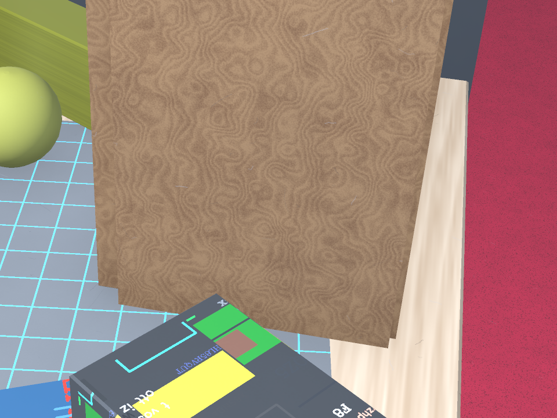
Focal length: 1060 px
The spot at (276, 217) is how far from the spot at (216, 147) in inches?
1.9 inches
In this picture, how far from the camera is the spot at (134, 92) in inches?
20.1 inches
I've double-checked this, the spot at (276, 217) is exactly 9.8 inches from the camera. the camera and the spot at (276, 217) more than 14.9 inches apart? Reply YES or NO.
NO
